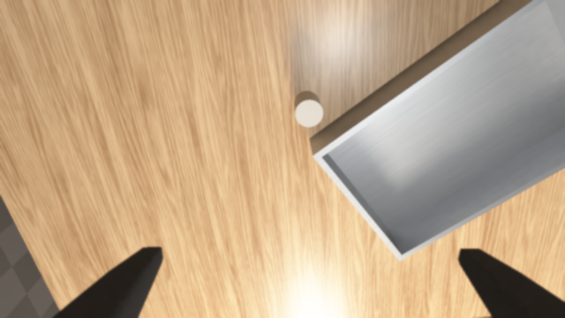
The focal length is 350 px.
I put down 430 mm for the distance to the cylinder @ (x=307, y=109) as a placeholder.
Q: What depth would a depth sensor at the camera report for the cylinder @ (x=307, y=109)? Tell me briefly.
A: It's 355 mm away.
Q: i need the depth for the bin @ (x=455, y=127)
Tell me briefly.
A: Close to 402 mm.
